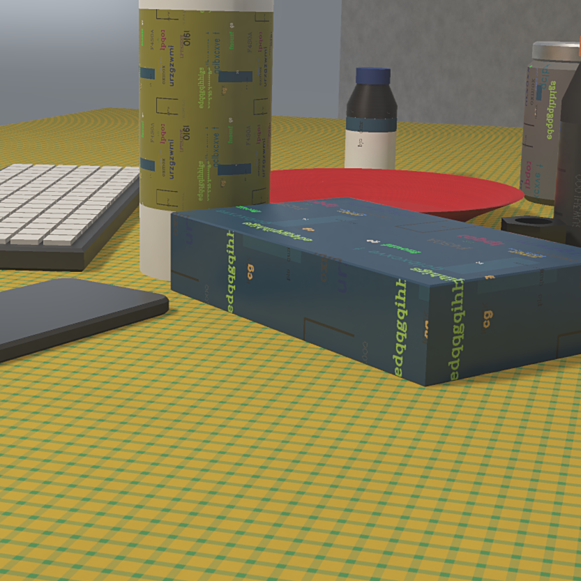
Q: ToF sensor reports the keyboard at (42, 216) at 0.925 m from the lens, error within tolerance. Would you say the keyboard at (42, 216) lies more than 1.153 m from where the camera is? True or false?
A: False.
